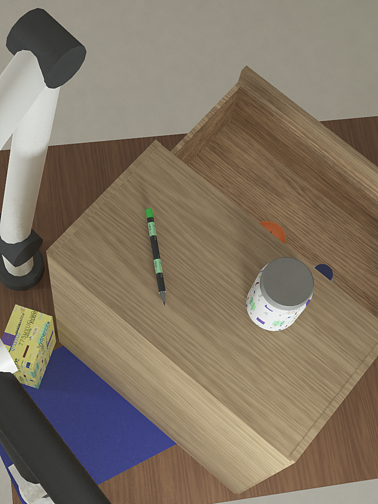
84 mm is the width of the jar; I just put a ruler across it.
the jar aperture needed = 84 mm.
